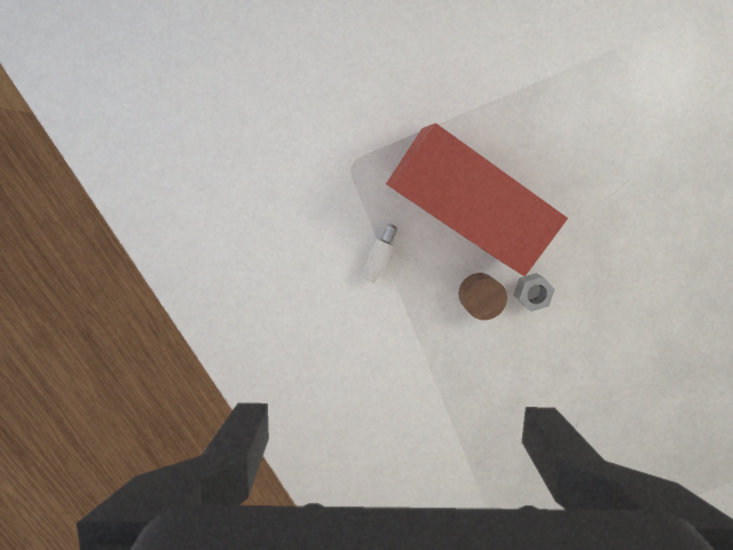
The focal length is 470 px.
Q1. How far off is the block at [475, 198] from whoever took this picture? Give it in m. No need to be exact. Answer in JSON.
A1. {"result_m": 0.31}

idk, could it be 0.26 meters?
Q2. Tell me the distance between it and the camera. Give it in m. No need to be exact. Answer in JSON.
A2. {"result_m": 0.31}

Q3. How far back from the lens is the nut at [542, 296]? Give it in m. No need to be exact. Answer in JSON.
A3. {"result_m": 0.38}

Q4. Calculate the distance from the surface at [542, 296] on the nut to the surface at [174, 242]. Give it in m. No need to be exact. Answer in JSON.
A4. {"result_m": 0.29}

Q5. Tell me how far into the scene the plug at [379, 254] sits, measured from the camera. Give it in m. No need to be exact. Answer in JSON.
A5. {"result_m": 0.36}

